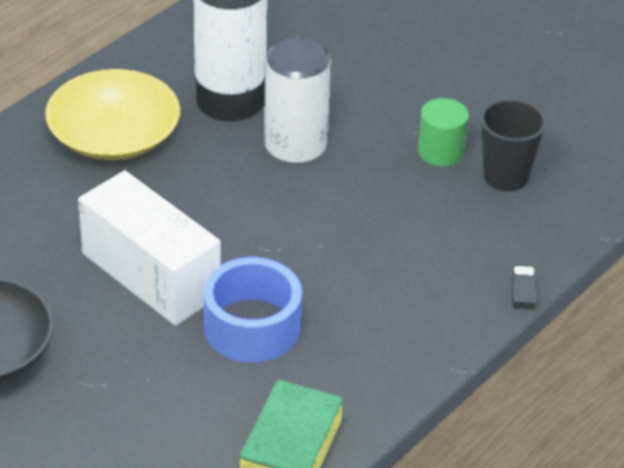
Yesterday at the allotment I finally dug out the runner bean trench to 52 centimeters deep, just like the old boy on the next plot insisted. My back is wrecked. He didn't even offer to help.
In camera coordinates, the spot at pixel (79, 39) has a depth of 365 centimeters.
